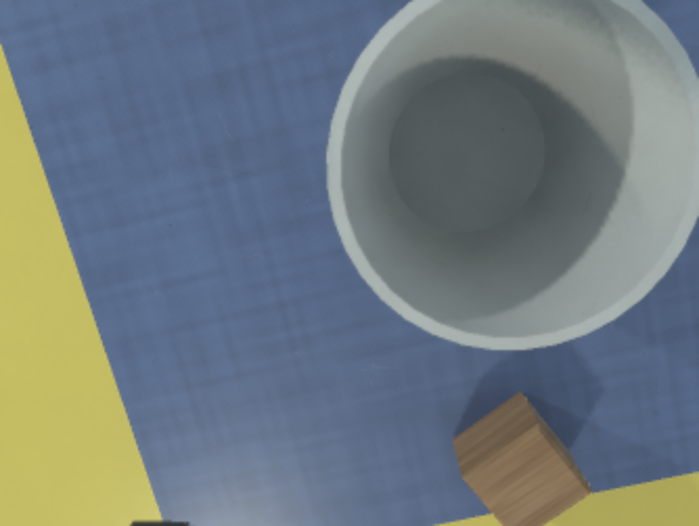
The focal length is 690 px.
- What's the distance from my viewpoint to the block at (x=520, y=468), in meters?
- 0.223 m
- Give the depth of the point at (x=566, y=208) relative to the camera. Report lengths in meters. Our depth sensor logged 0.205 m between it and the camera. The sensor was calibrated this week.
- 0.205 m
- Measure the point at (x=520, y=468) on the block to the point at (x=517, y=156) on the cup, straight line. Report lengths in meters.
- 0.102 m
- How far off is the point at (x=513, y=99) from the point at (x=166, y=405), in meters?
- 0.163 m
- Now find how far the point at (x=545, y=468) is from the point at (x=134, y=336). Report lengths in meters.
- 0.15 m
